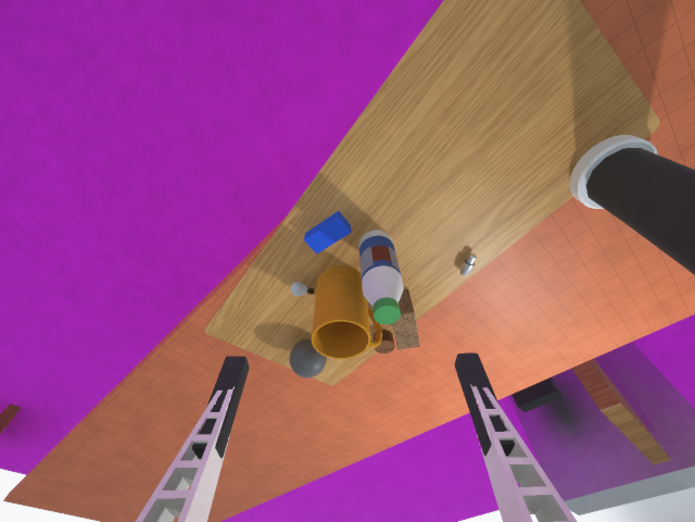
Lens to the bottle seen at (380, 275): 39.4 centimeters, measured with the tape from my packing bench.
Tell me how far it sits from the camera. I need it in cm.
39.4 centimeters
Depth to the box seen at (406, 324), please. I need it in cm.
approx. 52.2 centimeters
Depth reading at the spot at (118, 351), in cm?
approx. 216.3 centimeters
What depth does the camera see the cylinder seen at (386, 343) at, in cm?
approx. 59.5 centimeters
